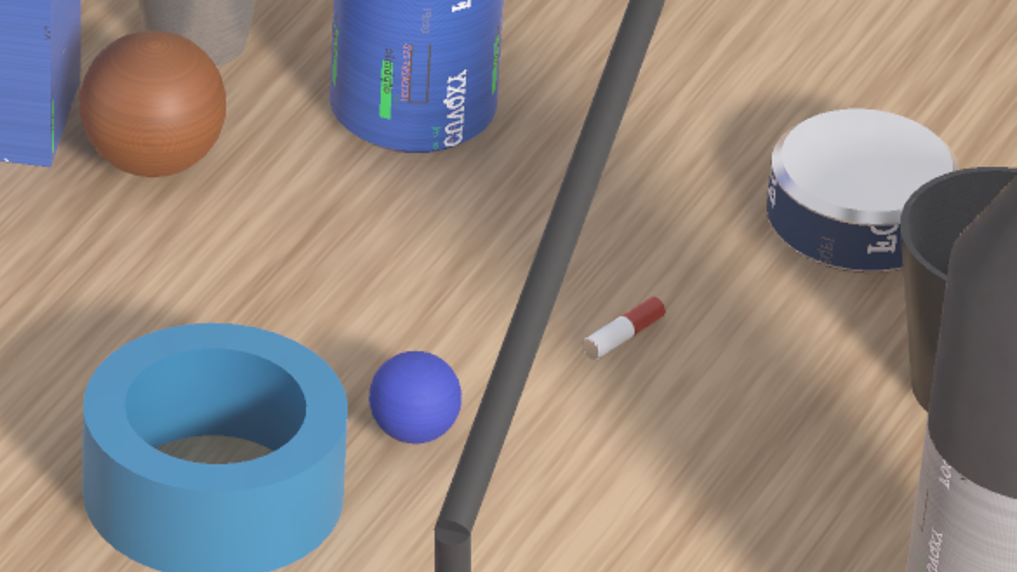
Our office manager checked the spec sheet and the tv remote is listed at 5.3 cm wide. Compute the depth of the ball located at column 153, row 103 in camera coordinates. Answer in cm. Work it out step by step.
True span ≈ 6.5 cm
Opposite edges: (80, 103), (225, 103)
Span in pixels = 225 - 80 = 145 px
Focal length ≈ 5160 px
Depth = focal length × true span / span in pixels = 5160 × 6.5 / 145 = 231.3 cm
